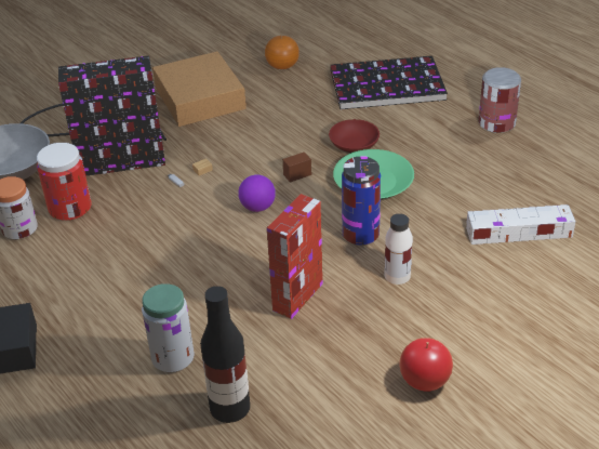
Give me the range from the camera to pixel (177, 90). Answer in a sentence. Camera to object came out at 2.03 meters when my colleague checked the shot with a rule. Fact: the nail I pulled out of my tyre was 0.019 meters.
The camera is 2.03 meters from pixel (177, 90).
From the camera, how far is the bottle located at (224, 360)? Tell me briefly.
1.36 meters from the camera.
